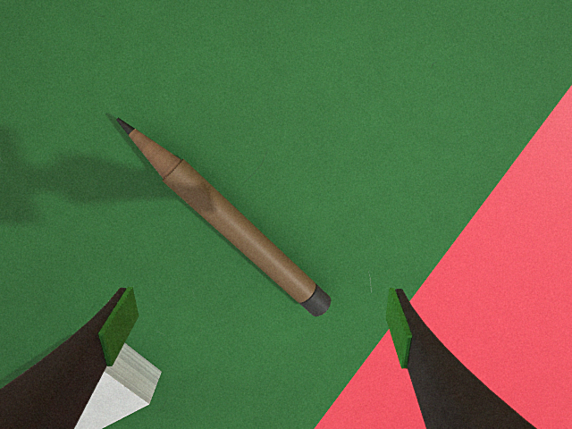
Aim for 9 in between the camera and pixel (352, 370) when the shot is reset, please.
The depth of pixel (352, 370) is 9.8 in.
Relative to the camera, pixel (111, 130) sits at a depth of 7 in.
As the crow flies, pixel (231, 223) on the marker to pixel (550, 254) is 6.3 in.
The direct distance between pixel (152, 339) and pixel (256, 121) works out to 6 in.
